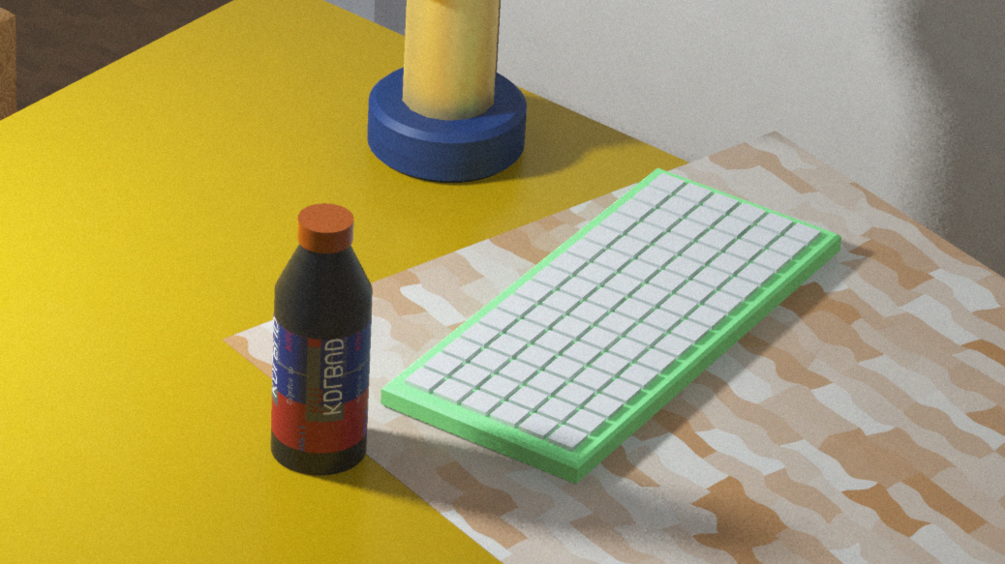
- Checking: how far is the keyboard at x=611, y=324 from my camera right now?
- roughly 239cm
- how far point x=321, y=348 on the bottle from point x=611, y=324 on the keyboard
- roughly 22cm
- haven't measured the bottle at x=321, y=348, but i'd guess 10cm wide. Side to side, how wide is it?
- roughly 5cm
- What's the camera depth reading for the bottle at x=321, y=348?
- roughly 223cm
